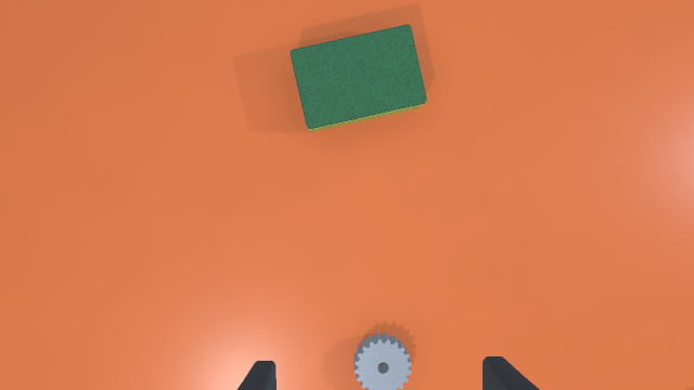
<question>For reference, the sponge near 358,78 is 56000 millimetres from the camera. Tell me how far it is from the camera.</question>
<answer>I think there's been a mix-up: it looks like 445 millimetres, not 56000 millimetres.</answer>
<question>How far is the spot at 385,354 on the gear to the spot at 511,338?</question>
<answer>121 millimetres.</answer>
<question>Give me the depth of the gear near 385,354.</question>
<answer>468 millimetres.</answer>
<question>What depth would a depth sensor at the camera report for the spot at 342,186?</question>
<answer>485 millimetres.</answer>
